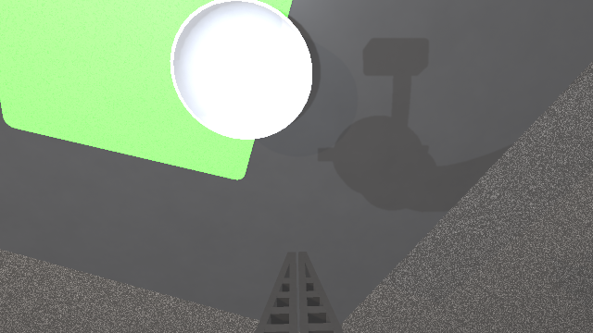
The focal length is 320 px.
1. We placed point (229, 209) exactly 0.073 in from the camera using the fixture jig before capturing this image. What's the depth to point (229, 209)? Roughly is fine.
That 0.073 in doesn't fit this picture. I'd estimate 20 in.
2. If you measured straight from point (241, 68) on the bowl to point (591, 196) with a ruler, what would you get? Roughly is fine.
72 in
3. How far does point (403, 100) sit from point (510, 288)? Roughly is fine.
76 in
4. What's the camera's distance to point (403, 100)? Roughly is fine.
16 in
